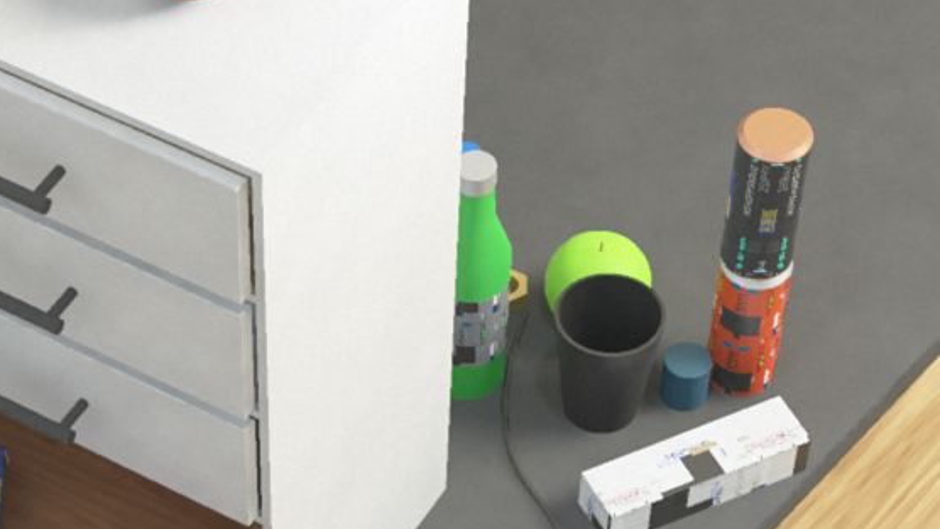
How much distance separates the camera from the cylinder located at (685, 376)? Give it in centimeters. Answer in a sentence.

The camera is 243 centimetres from the cylinder located at (685, 376).

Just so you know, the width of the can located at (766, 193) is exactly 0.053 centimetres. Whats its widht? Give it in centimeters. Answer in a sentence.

Roughly 5 centimetres. The 0.053 centimetres figure must have the wrong number or unit.

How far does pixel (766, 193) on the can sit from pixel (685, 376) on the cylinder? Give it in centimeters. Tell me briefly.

Around 19 centimetres.

